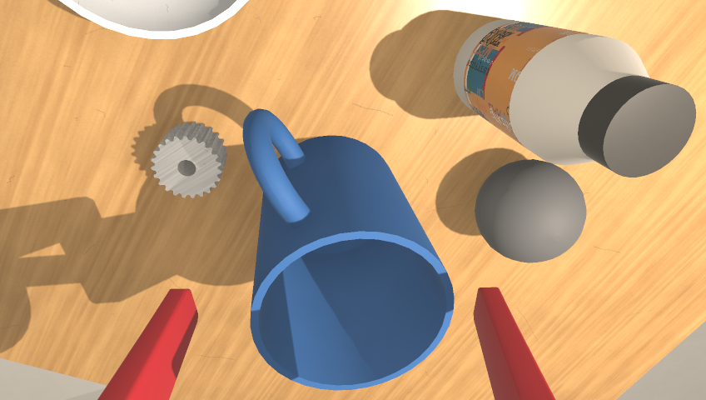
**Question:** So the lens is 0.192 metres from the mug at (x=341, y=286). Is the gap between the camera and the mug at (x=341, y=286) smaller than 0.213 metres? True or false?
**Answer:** True

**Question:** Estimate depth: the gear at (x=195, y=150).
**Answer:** It's 0.165 metres away.

